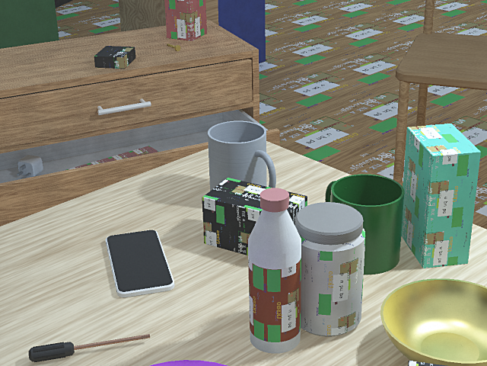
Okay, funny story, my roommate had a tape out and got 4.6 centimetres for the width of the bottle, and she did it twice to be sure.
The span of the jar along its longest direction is 12.3 centimetres.
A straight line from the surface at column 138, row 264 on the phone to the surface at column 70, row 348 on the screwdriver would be 15.5 centimetres long.
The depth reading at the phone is 88.7 centimetres.
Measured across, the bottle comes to 4.6 centimetres.
